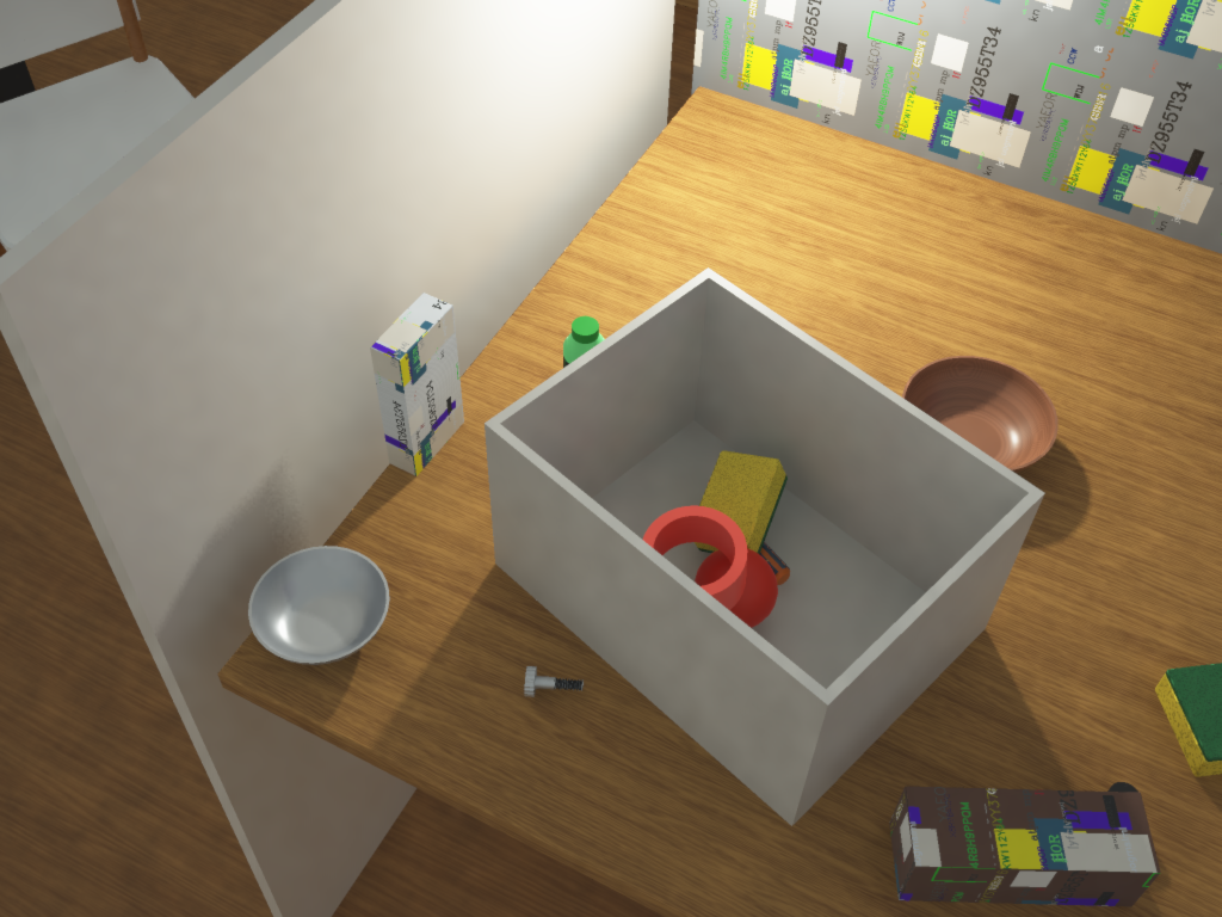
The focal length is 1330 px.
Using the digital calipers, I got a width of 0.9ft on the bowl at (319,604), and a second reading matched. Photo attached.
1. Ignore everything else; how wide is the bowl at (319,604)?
0.9ft
